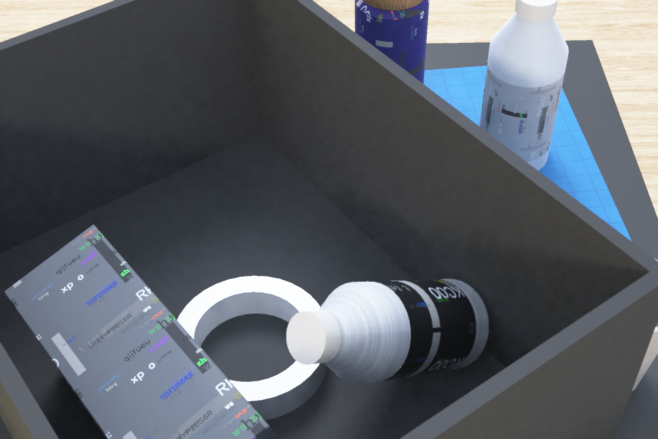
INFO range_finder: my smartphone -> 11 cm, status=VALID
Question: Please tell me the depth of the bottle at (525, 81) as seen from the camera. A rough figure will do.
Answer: 71 cm

